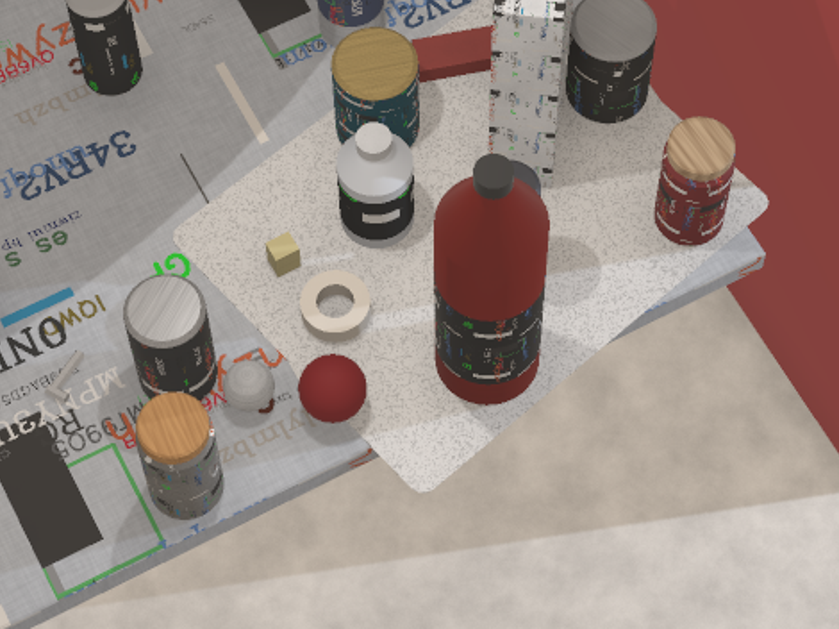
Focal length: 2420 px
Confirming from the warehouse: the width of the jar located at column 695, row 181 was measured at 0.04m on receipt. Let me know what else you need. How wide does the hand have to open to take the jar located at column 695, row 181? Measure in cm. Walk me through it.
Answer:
Actual size ≈ 4.0 cm (as stated)
So the width is 4.0 cm.
